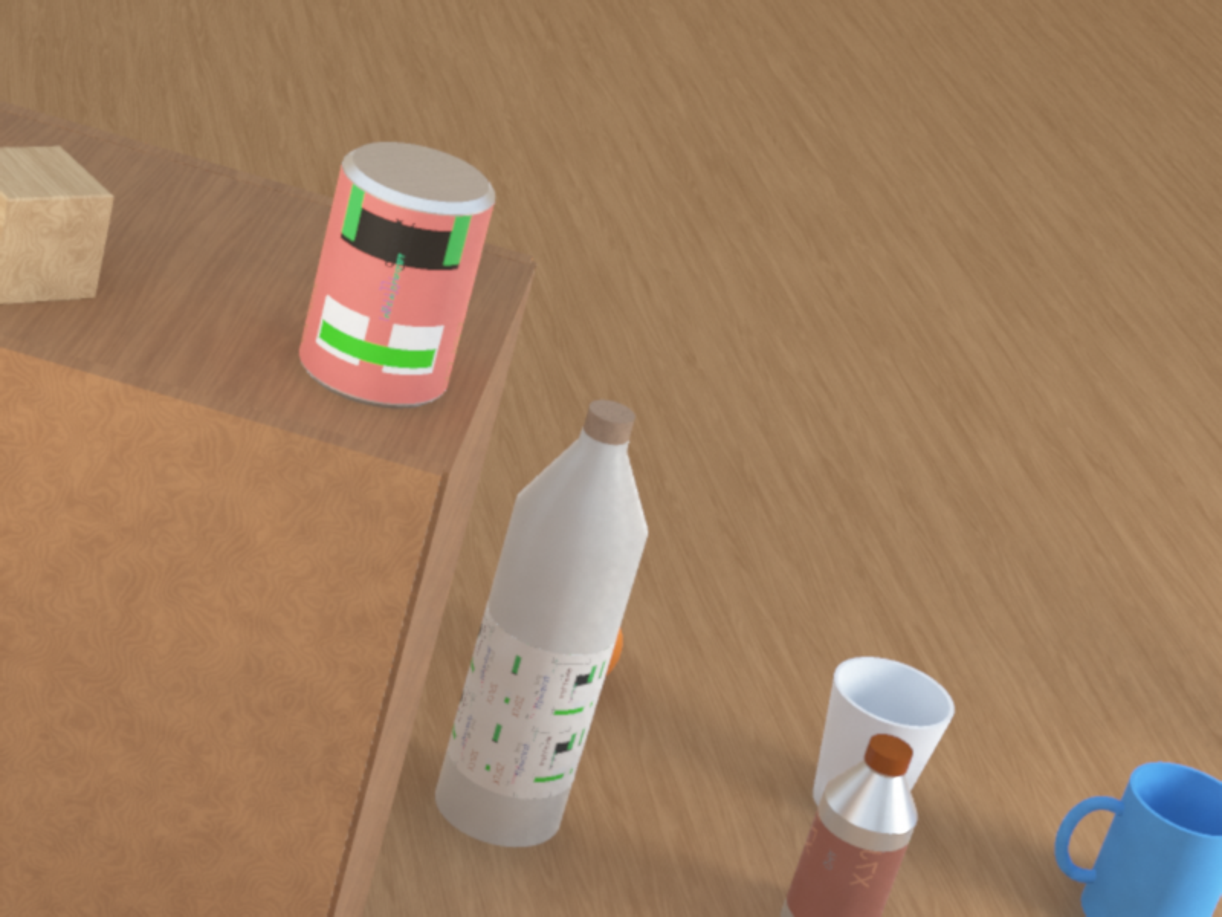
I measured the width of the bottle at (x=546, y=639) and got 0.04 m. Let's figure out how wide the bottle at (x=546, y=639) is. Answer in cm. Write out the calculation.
True size: about 4.0 cm (your figure)
Answer: 4.0 cm
